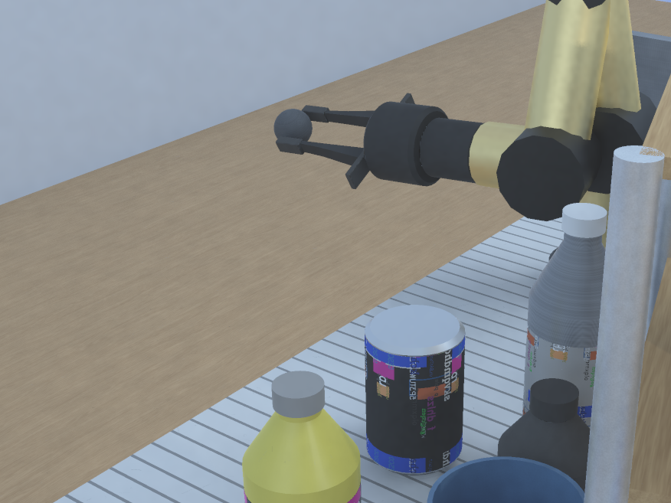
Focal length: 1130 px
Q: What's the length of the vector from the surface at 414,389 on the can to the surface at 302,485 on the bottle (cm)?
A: Around 18.6 cm.
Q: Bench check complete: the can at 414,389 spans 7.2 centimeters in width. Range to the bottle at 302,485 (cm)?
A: It's 63.3 cm away.
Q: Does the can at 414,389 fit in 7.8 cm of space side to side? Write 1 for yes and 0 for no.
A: 1
